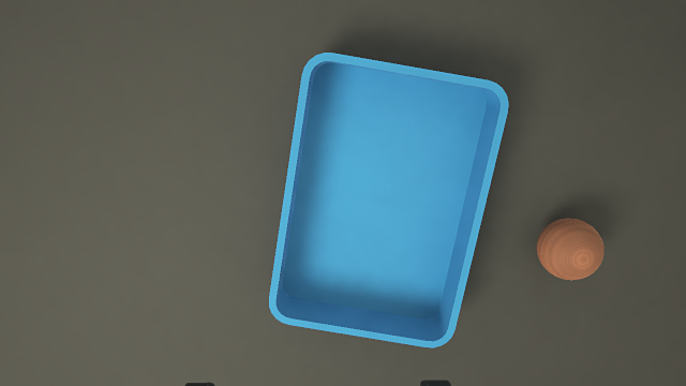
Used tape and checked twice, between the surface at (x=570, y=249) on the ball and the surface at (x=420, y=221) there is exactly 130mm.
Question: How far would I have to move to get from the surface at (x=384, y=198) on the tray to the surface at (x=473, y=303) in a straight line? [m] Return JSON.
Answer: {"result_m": 0.139}

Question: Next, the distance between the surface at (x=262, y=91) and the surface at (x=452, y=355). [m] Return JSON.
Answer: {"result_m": 0.319}

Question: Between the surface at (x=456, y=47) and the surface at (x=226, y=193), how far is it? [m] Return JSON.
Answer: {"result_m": 0.247}

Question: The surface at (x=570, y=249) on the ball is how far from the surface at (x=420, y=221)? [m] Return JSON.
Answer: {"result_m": 0.13}

